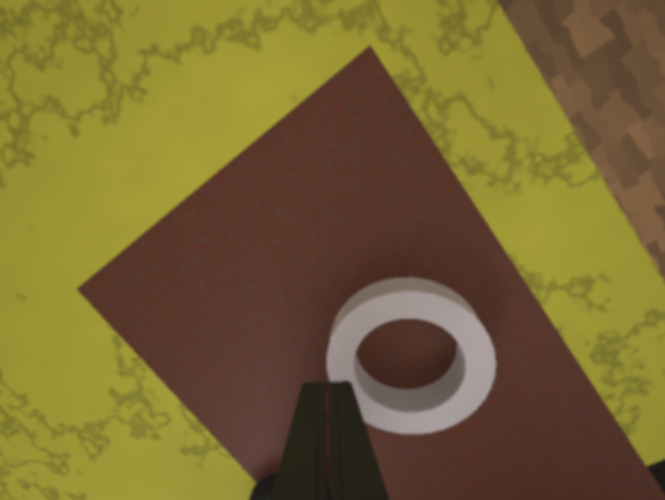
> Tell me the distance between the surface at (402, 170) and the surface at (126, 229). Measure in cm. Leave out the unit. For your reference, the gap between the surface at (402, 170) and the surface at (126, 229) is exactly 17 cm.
17
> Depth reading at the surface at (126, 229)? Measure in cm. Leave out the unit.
21
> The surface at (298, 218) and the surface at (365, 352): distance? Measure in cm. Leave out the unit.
10
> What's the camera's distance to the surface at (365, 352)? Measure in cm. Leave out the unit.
22
